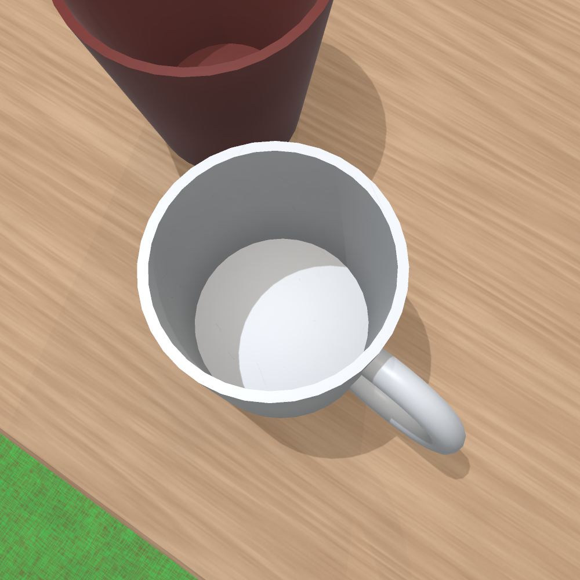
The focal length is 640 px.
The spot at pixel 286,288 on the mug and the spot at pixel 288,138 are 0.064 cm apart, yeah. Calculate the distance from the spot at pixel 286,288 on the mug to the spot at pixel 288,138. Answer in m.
I think there's been a mix-up: it looks like 0.064 m, not 0.064 cm.

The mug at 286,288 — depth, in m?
0.249 m.

